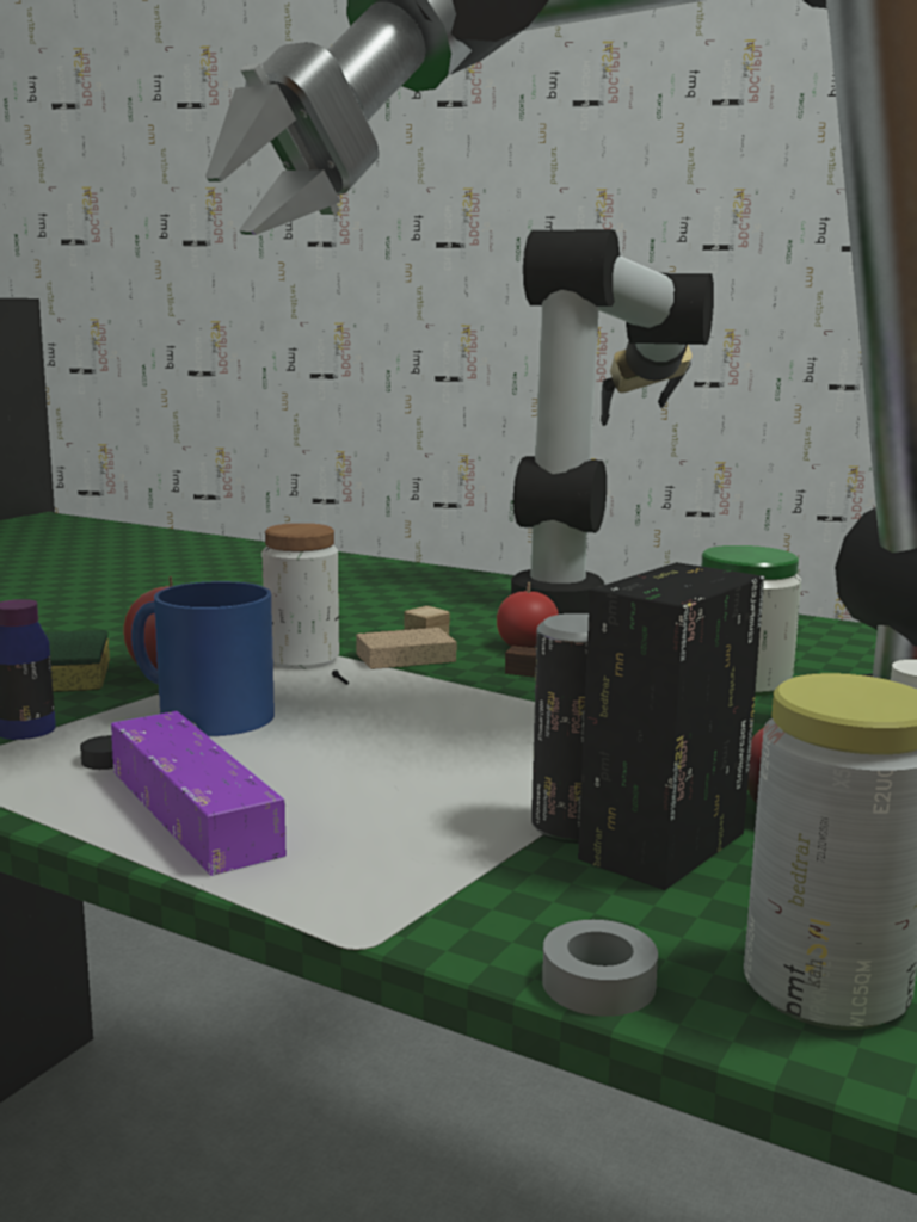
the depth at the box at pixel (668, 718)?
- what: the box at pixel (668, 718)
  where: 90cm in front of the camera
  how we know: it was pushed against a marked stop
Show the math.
Depth = 90.0 cm, as given
There's nothing to calculate: the depth is 90.0 cm.
